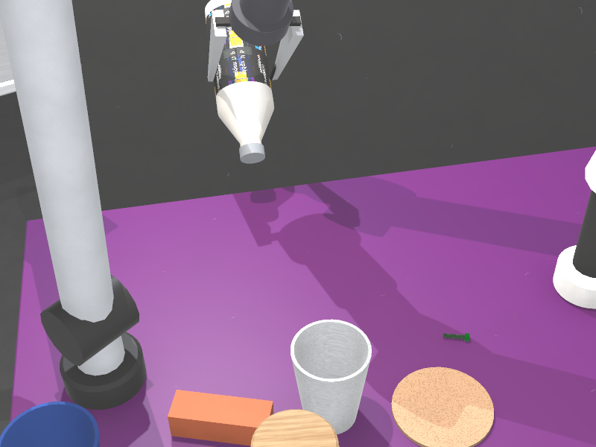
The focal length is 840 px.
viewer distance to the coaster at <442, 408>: 0.809 m
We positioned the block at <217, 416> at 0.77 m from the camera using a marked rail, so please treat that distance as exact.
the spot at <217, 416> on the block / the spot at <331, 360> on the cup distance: 0.119 m
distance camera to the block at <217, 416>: 0.77 m
